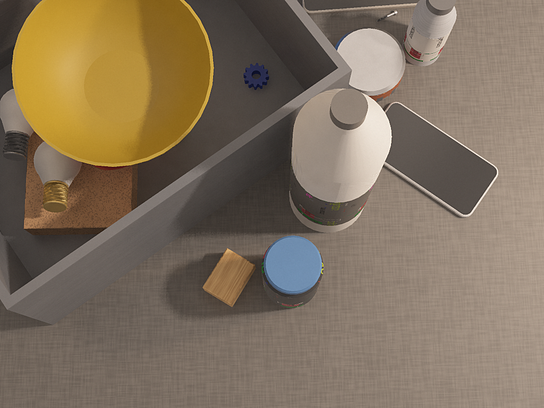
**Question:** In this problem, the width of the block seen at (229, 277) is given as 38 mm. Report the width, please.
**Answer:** 38 mm.

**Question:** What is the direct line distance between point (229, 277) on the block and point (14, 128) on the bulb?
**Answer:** 280 mm.

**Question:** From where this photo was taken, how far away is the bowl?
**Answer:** 889 mm.

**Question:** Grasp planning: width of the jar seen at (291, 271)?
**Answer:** 59 mm.

